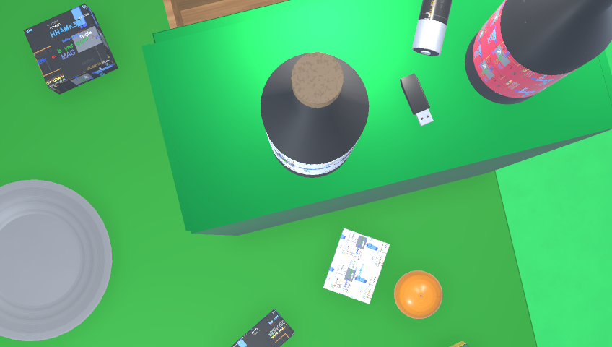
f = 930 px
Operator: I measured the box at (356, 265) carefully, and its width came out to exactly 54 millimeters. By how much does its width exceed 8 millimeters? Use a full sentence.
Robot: That comes to 46 millimeters.
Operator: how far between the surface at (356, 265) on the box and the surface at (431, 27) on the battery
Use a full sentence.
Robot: Going straight from the surface at (356, 265) on the box to the surface at (431, 27) on the battery covers 478 millimeters.
